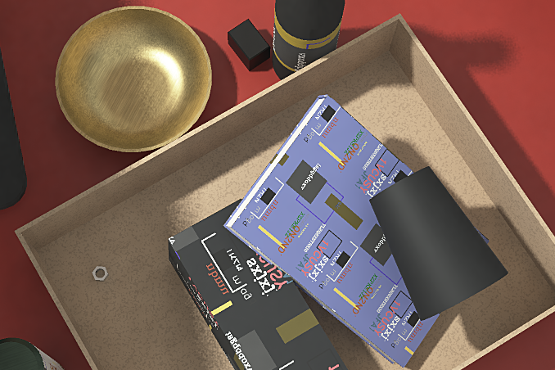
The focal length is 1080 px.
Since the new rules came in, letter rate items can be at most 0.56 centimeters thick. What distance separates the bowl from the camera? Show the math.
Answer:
Physical size ≈ 14.7 cm
Edge pixels: (56, 78), (211, 78)
Size in the image = 211 - 56 = 155 px
Distance from the camera = focal length * physical size / size in the image = 1080 * 14.7 / 155 = 102.4 cm
